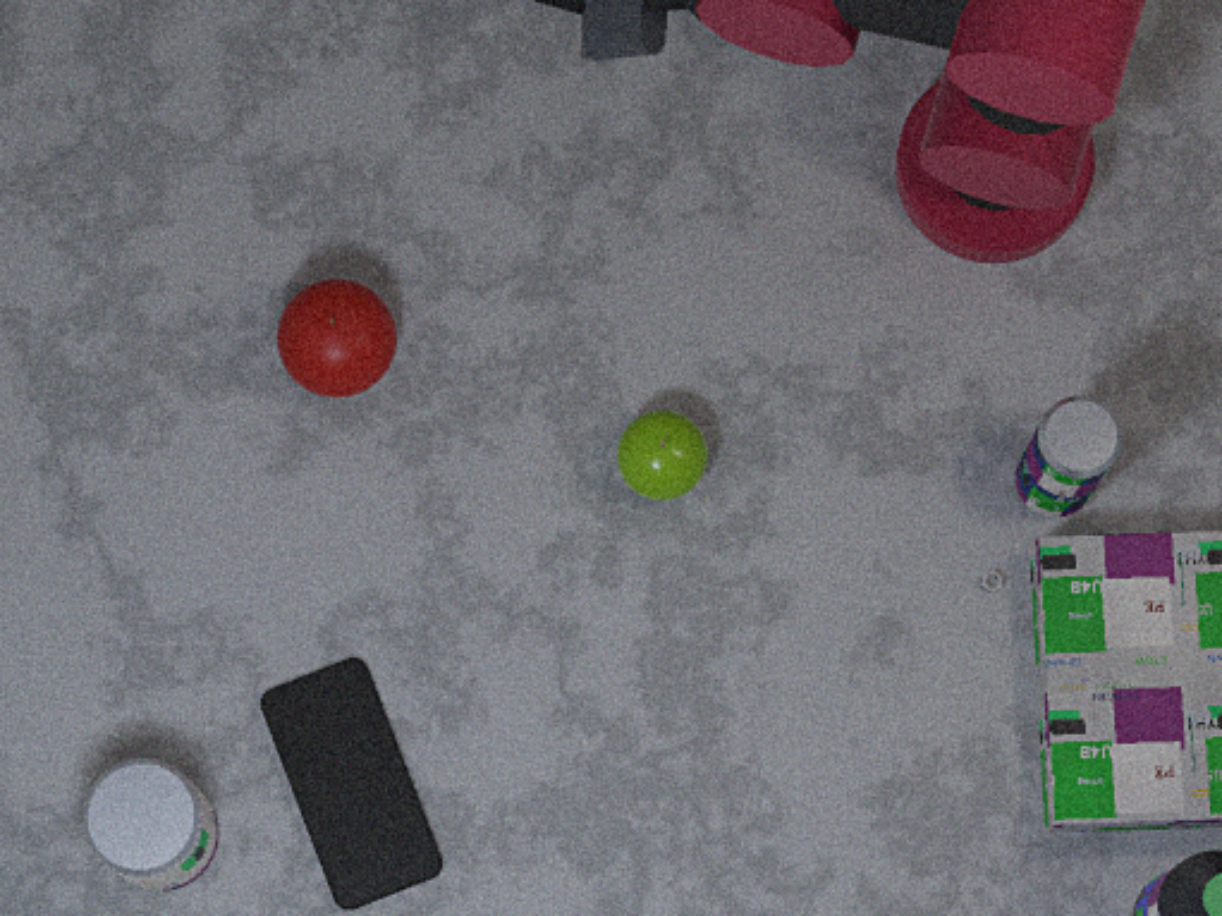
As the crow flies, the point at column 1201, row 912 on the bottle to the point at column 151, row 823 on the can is 0.65 m.
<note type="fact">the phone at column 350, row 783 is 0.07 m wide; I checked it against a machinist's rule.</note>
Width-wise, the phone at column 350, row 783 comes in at 0.07 m.
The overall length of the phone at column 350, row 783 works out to 0.14 m.
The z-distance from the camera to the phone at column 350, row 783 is 2.14 m.
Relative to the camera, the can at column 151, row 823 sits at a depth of 2.04 m.
